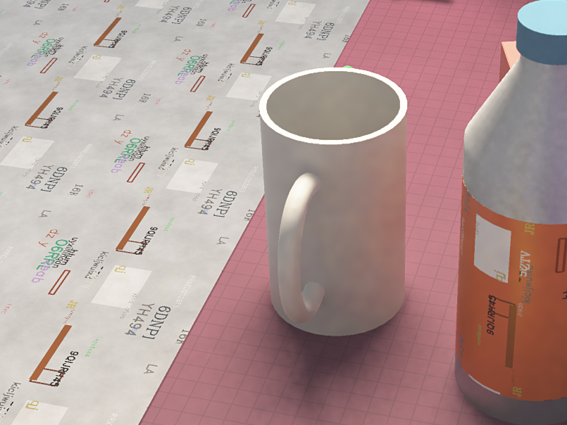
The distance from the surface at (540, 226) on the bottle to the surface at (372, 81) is 5.3 inches.
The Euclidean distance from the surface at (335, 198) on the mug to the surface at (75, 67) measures 67.5 inches.
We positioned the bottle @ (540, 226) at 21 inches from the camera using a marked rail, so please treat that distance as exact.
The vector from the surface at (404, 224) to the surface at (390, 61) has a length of 9.7 inches.
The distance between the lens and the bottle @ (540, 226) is 21 inches.
